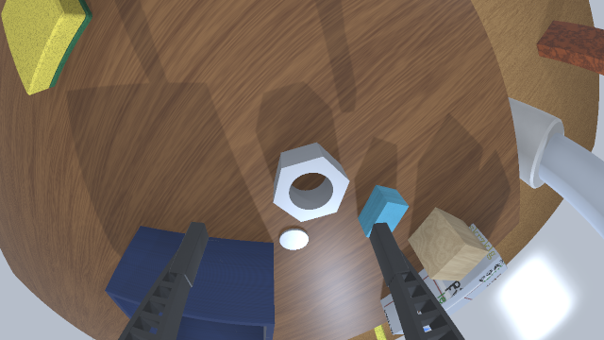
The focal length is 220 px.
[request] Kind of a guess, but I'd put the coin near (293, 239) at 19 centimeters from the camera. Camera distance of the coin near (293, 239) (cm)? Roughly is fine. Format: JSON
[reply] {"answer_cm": 16}
